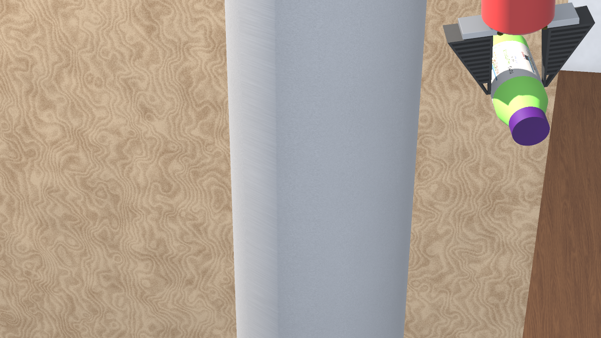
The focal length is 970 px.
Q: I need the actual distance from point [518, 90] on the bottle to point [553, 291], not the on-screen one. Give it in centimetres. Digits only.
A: 184
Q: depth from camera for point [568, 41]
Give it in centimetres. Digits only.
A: 76.9
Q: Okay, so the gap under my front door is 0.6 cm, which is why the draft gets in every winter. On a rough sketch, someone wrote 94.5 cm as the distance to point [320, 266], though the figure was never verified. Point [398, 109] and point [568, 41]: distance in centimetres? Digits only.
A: 46.2
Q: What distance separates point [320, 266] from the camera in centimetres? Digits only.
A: 37
